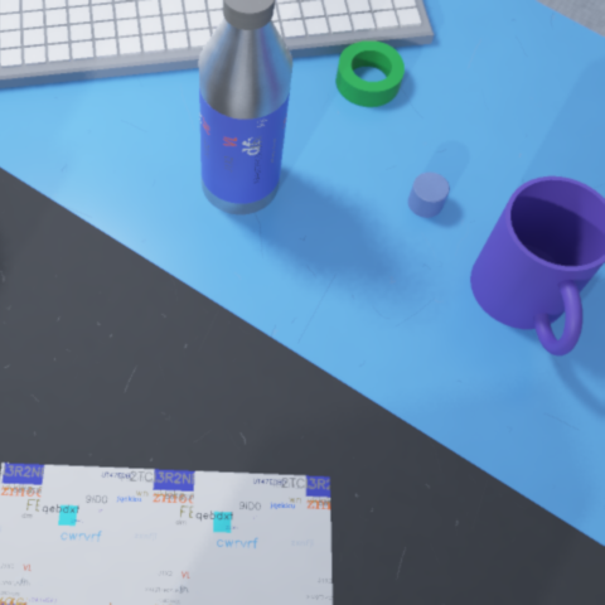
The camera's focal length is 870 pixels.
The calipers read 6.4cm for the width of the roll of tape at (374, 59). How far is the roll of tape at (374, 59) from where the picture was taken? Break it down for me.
Real size = 6.4 cm (as stated)
Opposite edges: (338, 68), (401, 80)
Size in the image = √((401 − 338)² + (80 − 68)²) = 64 px
Distance = focal length × real size / size in the image = 870 × 6.4 / 64 = 87.0 cm
